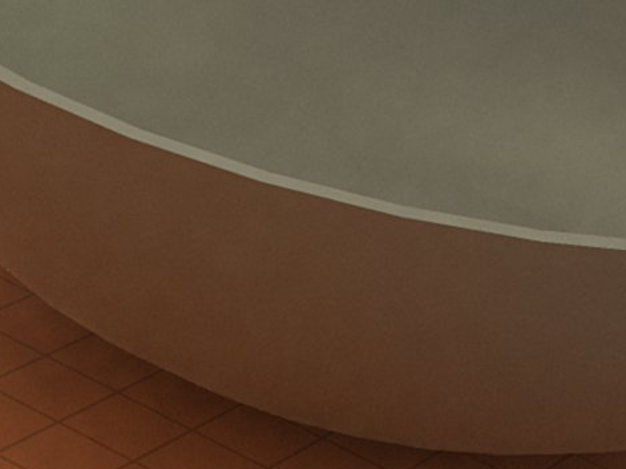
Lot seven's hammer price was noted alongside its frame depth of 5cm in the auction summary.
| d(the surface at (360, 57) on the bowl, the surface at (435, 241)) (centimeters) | 16 |
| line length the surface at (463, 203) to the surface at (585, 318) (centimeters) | 13 |
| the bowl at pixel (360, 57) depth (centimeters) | 49 |
